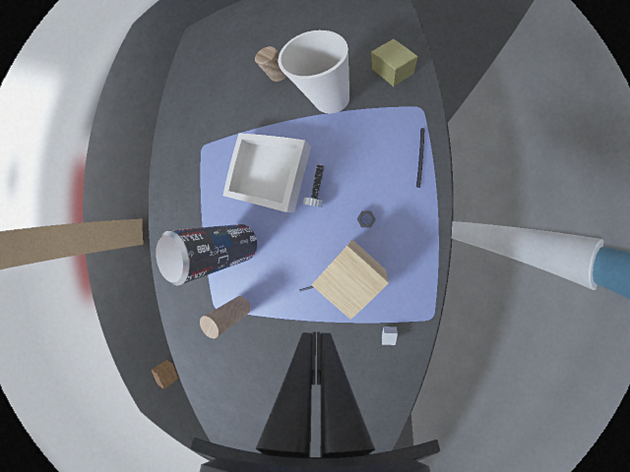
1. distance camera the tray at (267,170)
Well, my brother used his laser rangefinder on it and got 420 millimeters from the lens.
420 millimeters.
